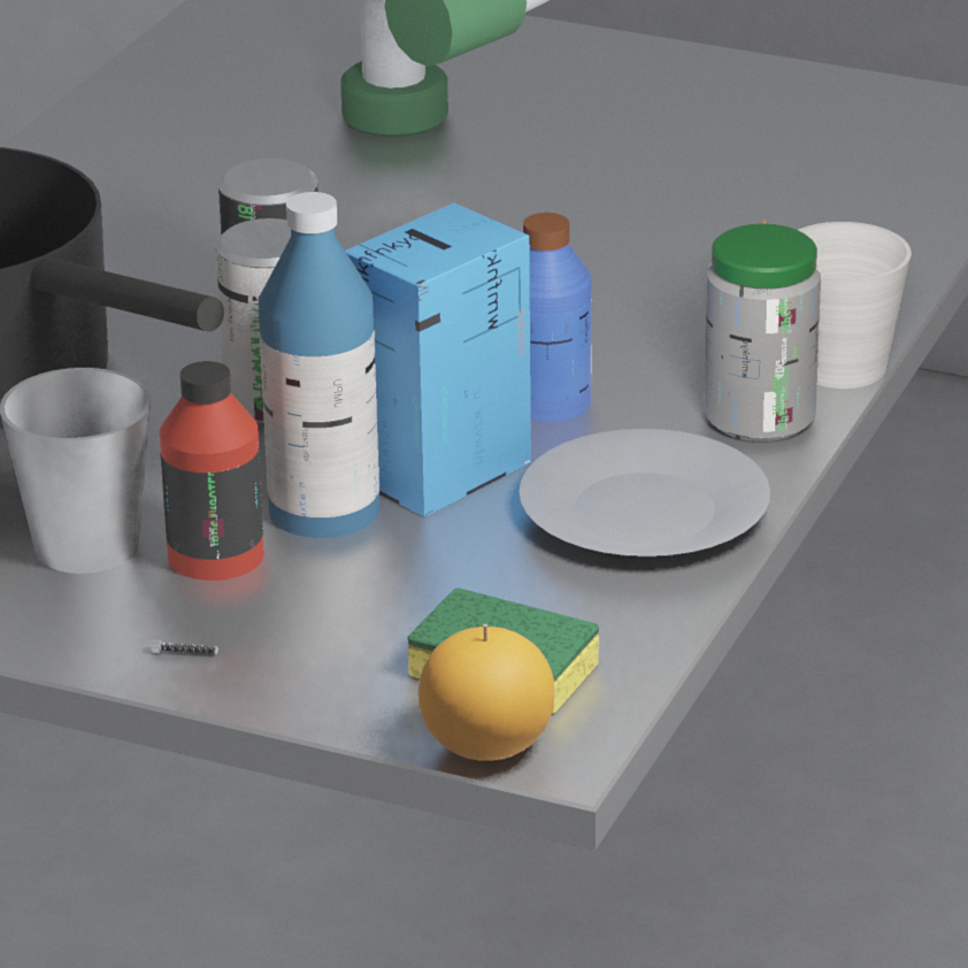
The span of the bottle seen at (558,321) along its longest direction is 0.14 metres.
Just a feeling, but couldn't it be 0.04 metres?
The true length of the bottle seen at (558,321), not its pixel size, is 0.14 metres.
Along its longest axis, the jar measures 0.14 metres.
